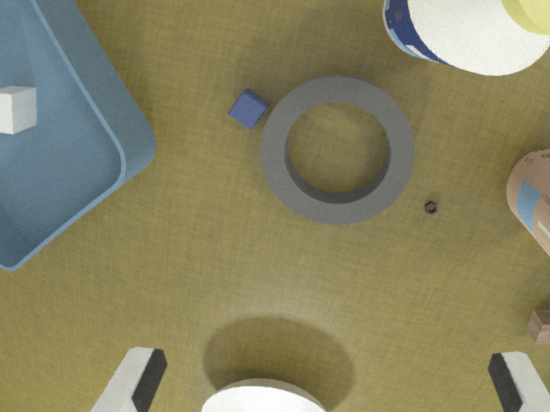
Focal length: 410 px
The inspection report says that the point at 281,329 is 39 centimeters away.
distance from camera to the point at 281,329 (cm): 39
